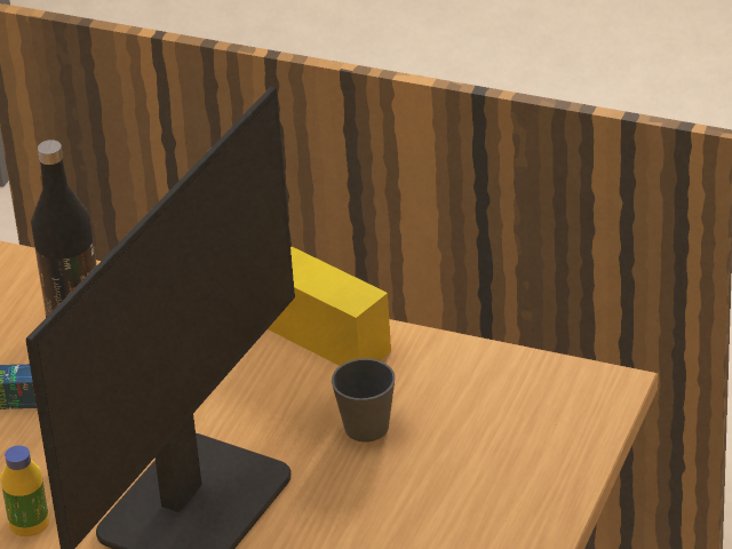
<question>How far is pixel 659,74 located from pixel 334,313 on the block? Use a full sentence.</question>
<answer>Going straight from pixel 334,313 on the block to pixel 659,74 covers 197 cm.</answer>
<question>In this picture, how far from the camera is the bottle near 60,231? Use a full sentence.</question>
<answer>The bottle near 60,231 has a depth from the camera of 365 cm.</answer>
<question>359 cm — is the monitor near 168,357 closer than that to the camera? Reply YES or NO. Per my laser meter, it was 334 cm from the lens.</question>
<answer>YES.</answer>
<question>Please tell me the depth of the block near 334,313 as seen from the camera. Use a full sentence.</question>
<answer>The depth of the block near 334,313 is 366 cm.</answer>
